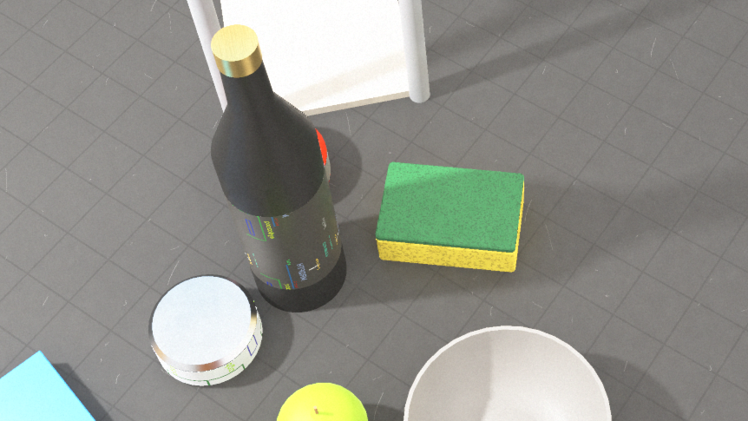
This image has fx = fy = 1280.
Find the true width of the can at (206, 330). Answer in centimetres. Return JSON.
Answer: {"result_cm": 8.3}
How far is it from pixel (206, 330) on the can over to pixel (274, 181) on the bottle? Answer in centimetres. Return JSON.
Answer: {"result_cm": 17.6}
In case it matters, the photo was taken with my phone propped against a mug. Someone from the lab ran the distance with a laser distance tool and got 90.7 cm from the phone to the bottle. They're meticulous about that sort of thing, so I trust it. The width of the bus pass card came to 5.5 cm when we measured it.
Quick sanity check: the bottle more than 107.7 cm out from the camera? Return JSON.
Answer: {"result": false}
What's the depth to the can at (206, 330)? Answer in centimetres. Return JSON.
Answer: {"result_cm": 102.1}
